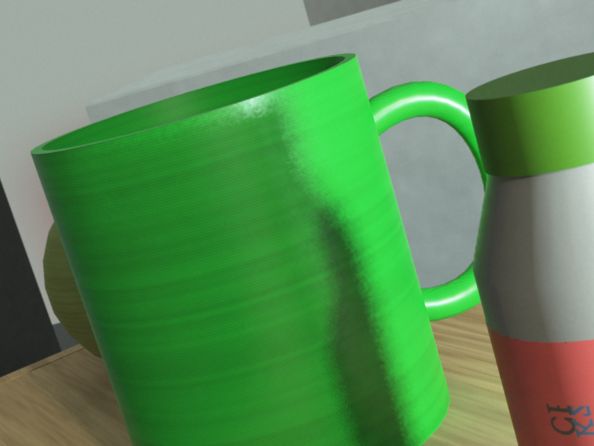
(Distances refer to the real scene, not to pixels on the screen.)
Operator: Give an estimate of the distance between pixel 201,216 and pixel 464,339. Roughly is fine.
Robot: 13 centimeters
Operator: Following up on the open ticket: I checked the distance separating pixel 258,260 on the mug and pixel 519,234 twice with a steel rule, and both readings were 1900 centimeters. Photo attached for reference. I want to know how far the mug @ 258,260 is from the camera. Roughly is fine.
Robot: 25 centimeters
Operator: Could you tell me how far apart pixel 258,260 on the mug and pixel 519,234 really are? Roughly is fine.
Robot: 1900 centimeters can't be right. It looks like about 9 centimeters.
